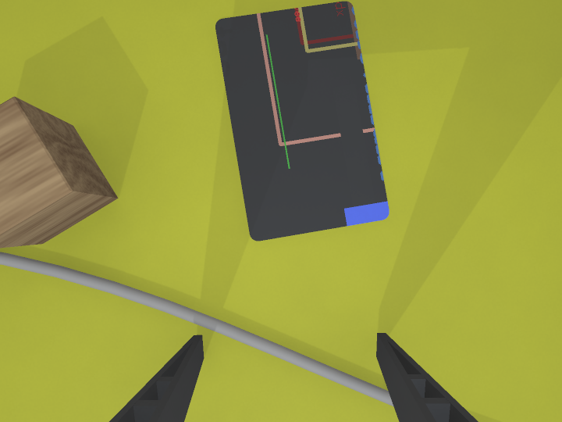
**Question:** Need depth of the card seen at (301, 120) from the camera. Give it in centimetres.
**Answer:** 13.6 cm

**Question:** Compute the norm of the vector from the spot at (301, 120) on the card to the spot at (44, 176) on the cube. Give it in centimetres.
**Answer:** 8.6 cm

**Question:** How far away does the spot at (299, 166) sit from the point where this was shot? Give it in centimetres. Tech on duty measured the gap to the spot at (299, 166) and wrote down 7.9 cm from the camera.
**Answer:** 7.9 cm

